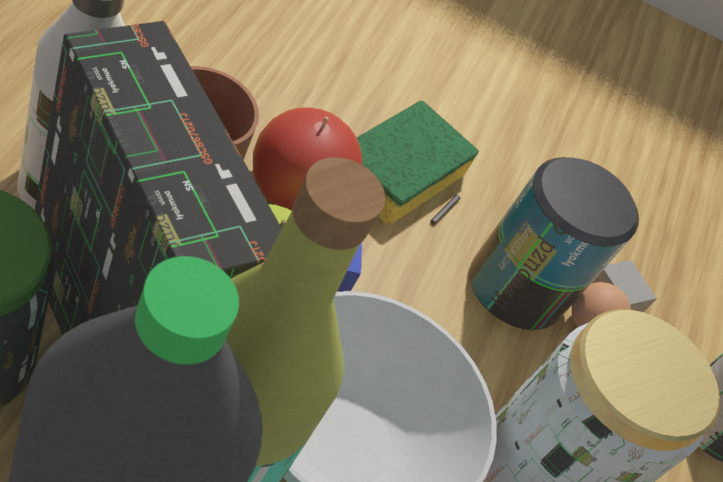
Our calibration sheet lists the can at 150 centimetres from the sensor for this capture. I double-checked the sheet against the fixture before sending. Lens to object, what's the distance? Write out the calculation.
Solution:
Distance from the camera = 150.0 cm (given)
So the depth is 150.0 cm.
